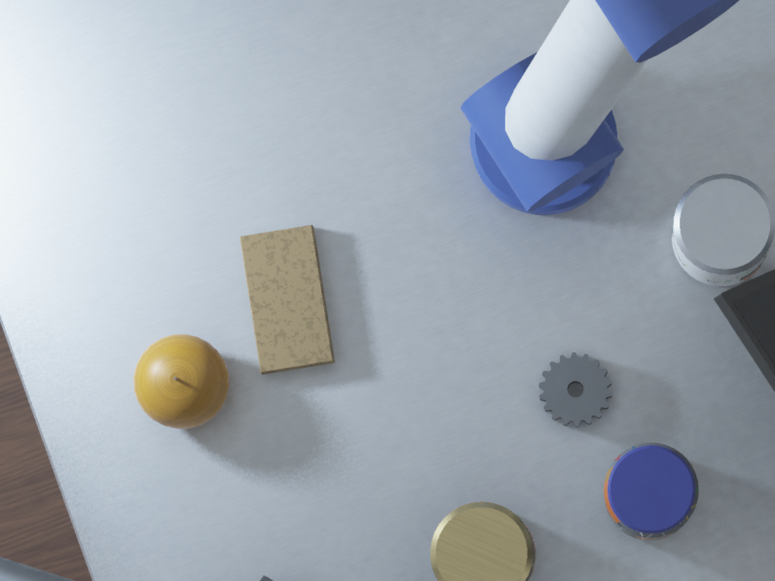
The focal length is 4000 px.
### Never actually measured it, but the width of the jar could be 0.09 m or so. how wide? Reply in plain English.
roughly 0.07 m

